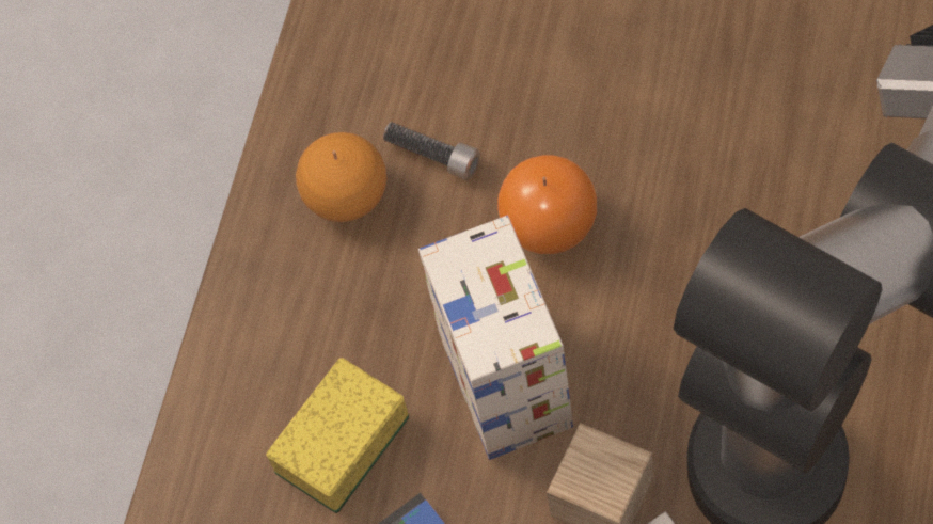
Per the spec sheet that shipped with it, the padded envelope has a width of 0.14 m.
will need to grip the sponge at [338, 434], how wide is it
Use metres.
0.06 m
